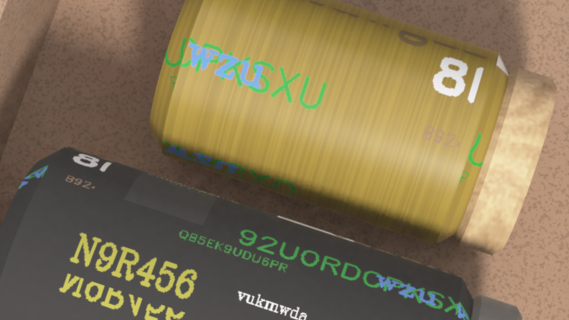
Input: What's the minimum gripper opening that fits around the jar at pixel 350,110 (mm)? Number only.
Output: 61
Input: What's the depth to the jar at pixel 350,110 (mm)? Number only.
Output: 542
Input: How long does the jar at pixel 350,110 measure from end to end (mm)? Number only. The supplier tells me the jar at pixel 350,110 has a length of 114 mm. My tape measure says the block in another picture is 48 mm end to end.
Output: 114
